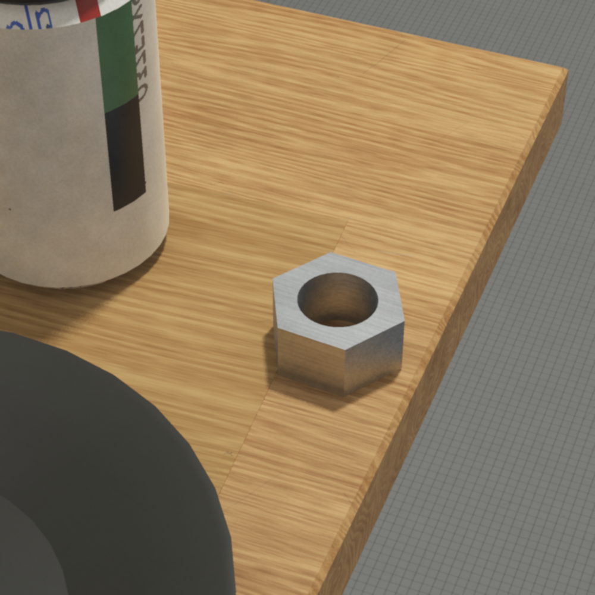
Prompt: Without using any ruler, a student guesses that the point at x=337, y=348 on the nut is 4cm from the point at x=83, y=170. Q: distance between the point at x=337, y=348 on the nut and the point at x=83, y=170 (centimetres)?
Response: 9.5 centimeters

